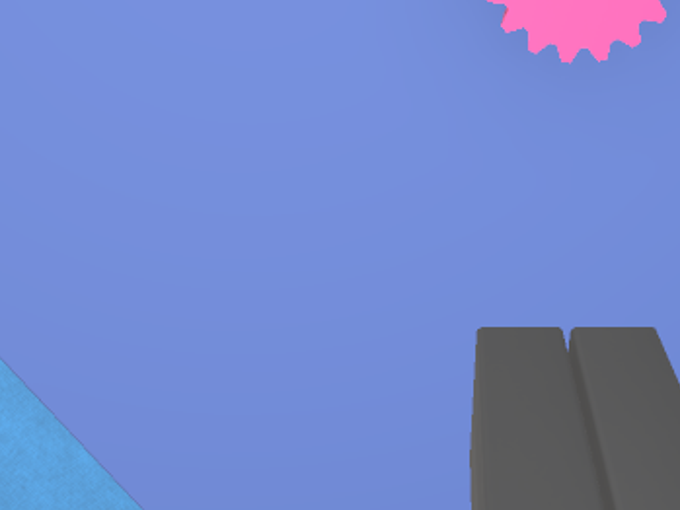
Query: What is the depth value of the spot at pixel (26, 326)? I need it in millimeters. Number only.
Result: 360
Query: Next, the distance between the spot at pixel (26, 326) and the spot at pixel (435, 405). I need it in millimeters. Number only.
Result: 130
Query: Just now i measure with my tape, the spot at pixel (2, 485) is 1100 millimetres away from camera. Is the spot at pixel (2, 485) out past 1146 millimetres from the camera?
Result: No.
